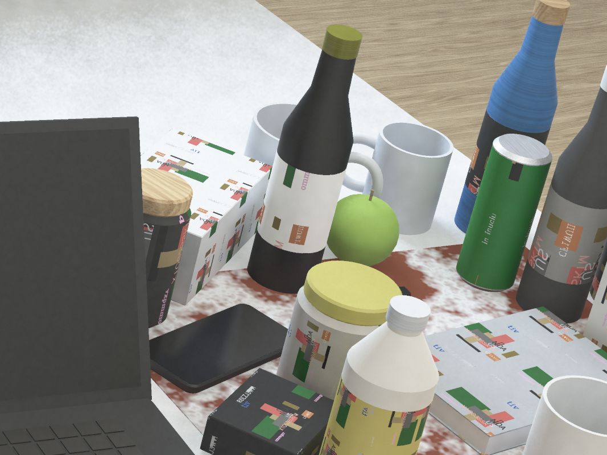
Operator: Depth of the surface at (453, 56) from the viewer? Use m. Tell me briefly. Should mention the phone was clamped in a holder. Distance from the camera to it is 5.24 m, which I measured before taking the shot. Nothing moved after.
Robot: The camera is 5.24 m from the surface at (453, 56).
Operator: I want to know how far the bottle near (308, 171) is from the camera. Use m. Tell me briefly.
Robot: The depth is 2.56 m.
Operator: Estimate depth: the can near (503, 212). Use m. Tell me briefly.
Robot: It's 2.68 m away.
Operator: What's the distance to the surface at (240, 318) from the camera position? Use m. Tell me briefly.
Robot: 2.53 m from the camera.
